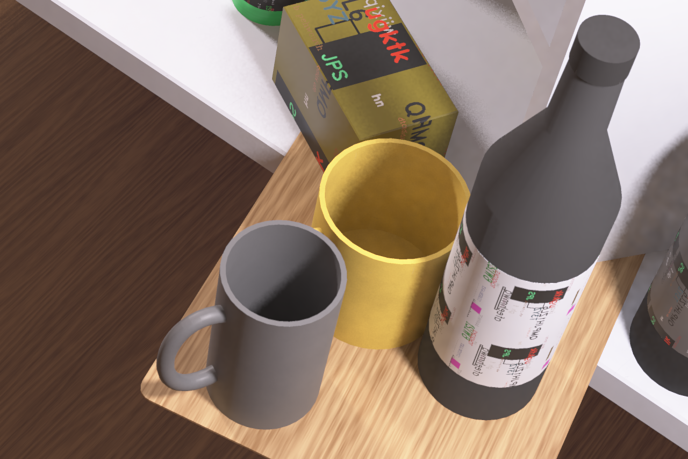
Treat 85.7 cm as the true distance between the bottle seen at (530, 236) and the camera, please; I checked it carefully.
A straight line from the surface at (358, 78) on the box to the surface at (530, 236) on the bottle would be 23.4 cm long.
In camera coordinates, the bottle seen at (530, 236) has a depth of 85.7 cm.
